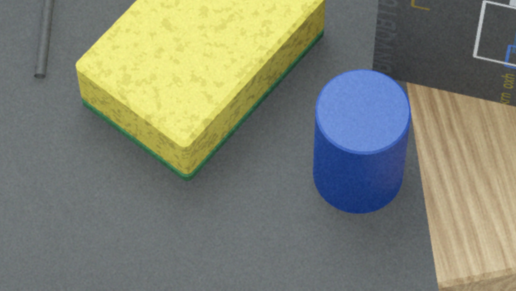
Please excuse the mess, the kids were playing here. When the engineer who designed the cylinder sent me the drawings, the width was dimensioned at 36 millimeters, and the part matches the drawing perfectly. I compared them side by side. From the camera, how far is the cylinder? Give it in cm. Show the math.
Actual size ~ 3.6 cm (from the question)
Endpoints: (314, 139), (406, 143)
Size in pixels = sqrt((406 - 314)**2 + (143 - 139)**2) = 92 px
Focal length ~ 2050 px
Distance from the camera = focal length * actual size / size in pixels = 2050 * 3.6 / 92 = 80.2 cm
